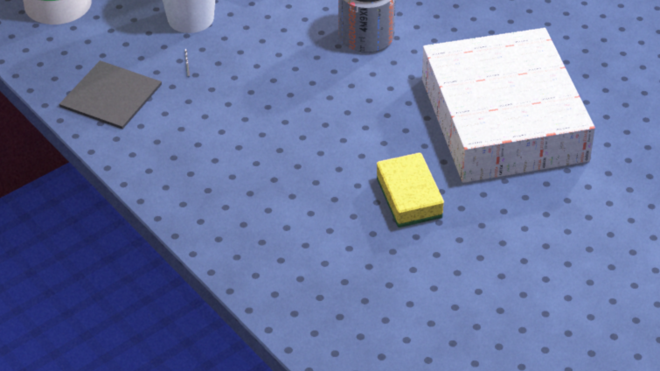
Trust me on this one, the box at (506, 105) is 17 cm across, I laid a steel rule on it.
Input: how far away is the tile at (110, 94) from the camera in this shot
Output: Approximately 190 cm.
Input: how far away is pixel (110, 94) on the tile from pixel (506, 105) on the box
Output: Approximately 49 cm.
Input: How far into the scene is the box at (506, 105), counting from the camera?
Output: Approximately 184 cm.
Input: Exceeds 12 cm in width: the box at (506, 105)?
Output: Yes.
